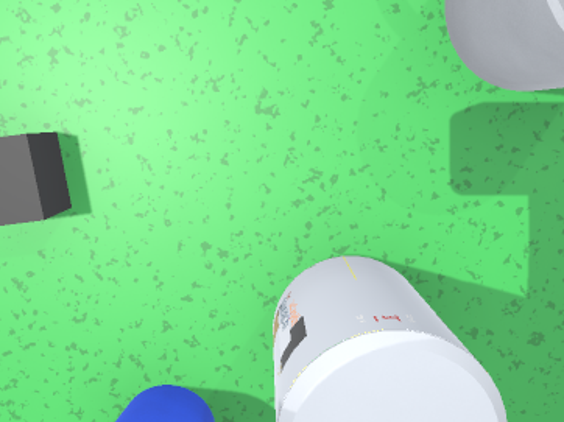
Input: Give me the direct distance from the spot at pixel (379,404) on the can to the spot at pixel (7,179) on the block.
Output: 17.2 cm
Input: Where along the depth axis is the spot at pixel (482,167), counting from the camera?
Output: 28.2 cm
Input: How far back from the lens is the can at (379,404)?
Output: 18.1 cm
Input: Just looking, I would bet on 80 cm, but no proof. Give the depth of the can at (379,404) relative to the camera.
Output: 18.1 cm
